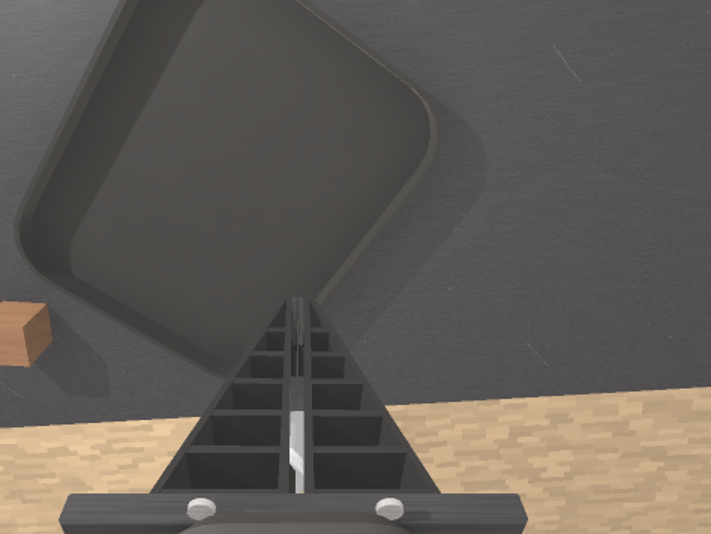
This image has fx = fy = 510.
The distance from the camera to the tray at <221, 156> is 14.8 inches.
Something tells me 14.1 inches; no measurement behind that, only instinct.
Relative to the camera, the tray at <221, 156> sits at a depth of 14.8 inches.
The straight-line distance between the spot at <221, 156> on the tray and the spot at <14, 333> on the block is 8.5 inches.
